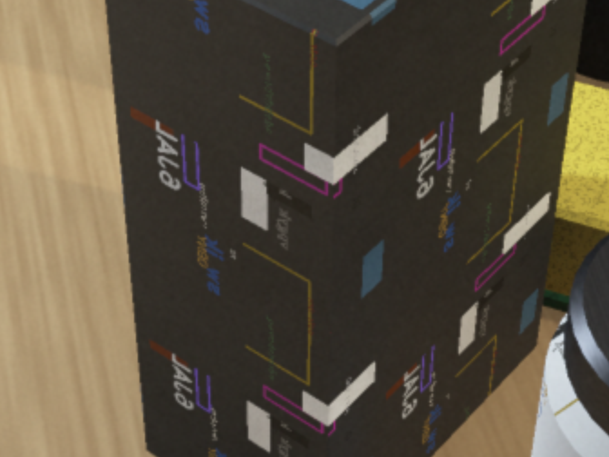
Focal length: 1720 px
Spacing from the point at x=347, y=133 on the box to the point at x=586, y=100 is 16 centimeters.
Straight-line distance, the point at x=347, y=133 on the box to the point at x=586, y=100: 16 centimeters.
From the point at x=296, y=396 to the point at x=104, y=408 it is 8 centimeters.
